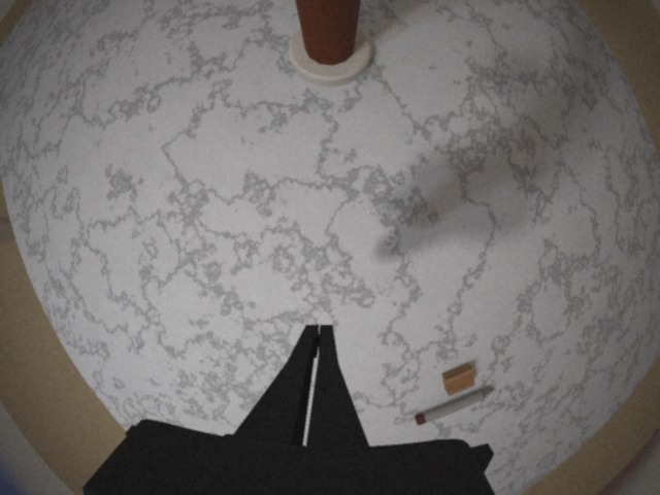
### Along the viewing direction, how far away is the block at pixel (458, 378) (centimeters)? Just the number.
29.6

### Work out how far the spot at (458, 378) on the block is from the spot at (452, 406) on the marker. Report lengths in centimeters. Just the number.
5

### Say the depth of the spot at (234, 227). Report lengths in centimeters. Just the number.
29.2

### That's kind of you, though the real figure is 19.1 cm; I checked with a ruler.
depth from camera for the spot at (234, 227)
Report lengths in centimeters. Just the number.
19.1

